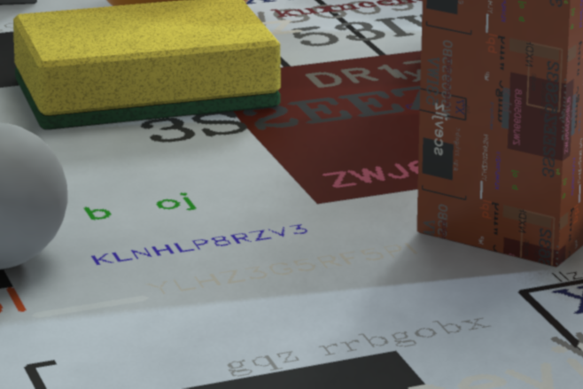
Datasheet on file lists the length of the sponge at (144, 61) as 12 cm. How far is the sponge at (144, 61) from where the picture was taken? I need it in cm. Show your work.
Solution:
True size: about 12.0 cm, as given
Edges: (15, 73), (279, 51)
Size in pixels = sqrt((279 - 15)^2 + (73 - 51)^2) = 265 px
Focal length: about 2190 px
Distance from the camera = focal length * true size / size in pixels = 2190 * 12.0 / 265 = 99.2 cm
